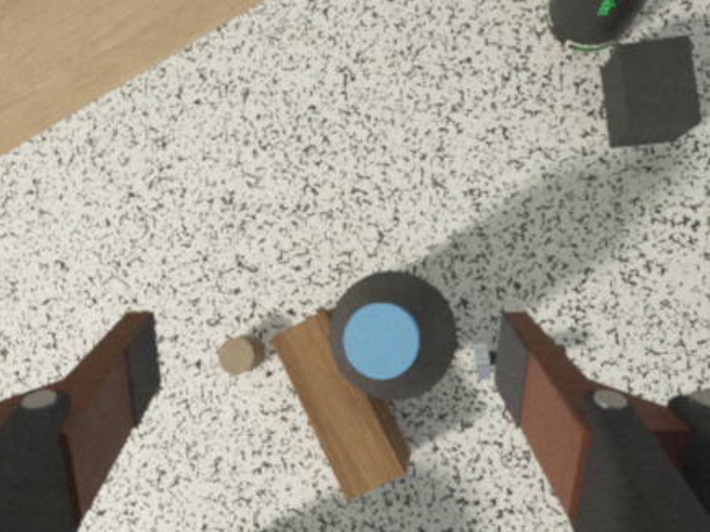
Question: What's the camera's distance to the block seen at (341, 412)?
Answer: 322 millimeters.

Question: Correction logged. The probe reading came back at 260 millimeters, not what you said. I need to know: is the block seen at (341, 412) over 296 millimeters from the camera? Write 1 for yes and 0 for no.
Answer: 0

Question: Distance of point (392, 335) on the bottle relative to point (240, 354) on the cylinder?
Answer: 132 millimeters

